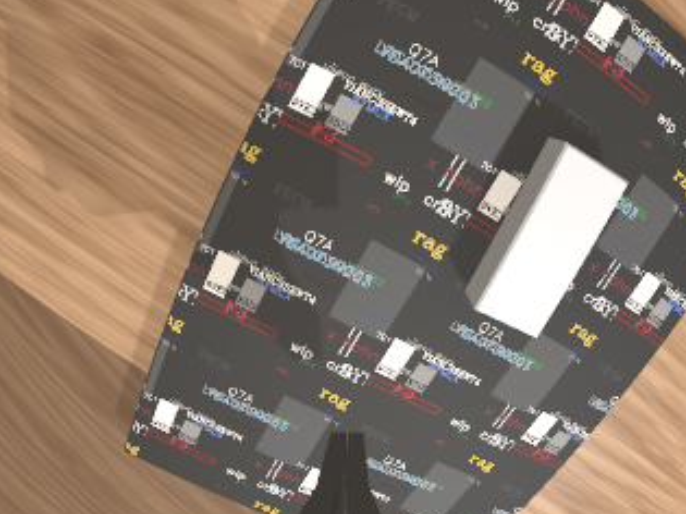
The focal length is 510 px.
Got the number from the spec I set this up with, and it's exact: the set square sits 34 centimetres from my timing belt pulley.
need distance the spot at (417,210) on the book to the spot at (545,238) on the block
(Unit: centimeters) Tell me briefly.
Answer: Estimated: 4.1 centimetres.
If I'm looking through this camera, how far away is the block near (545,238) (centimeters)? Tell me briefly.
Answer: Maybe 14.5 centimetres.
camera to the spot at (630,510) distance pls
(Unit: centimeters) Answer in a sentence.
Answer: The depth is 21.8 centimetres.
